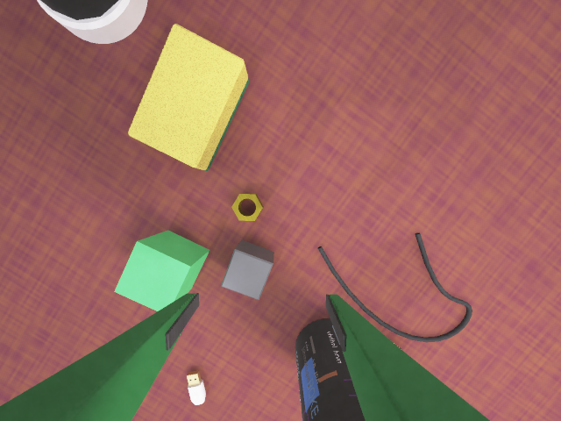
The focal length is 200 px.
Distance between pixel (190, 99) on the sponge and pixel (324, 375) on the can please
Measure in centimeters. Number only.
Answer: 24
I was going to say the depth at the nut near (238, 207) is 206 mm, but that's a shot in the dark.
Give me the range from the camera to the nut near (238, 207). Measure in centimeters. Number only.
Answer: 19.7
